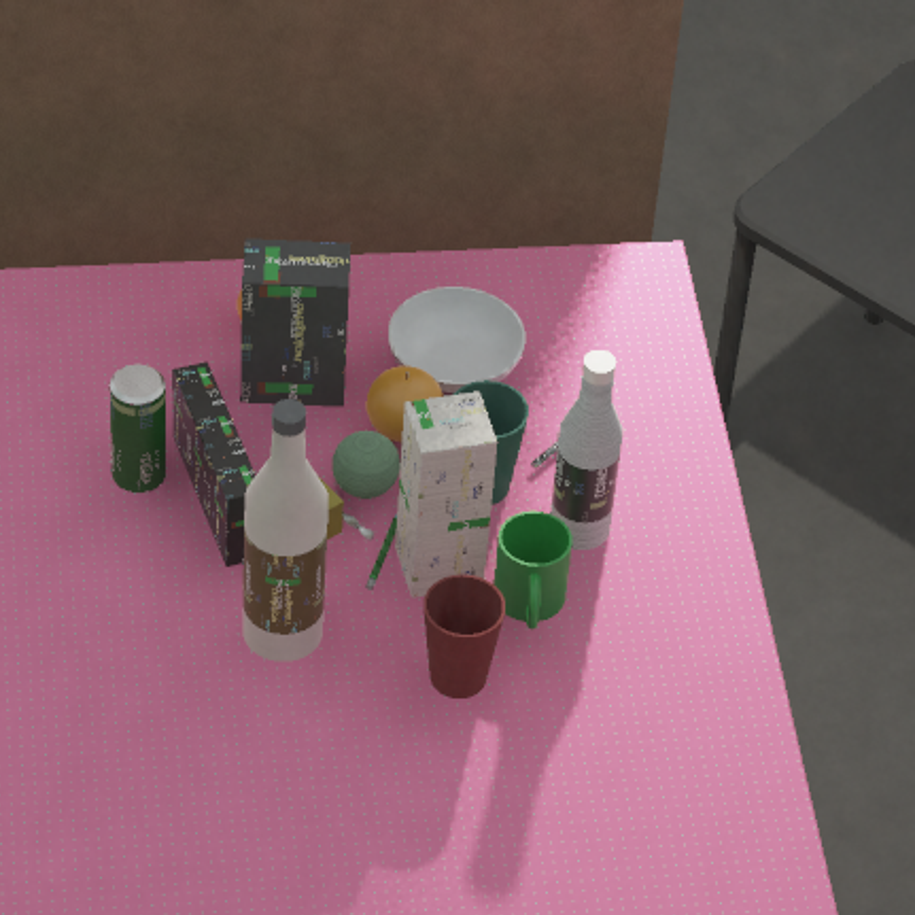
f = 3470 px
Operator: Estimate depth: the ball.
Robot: Depth: 336cm.
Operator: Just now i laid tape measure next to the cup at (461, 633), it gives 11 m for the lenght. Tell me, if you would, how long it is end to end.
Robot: 11 m can't be right. It looks like about 11cm.
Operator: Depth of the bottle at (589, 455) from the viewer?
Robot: The camera is 327cm from the bottle at (589, 455).
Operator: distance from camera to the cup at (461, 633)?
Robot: Roughly 325cm from the viewpoint.
